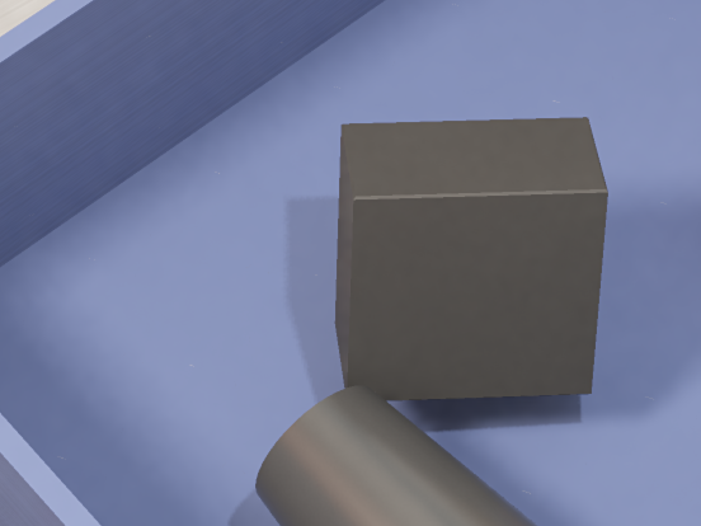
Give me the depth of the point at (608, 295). About 130.5 cm
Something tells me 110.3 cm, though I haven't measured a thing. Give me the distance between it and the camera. About 130.5 cm
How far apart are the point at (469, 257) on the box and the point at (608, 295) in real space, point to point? About 10.9 cm
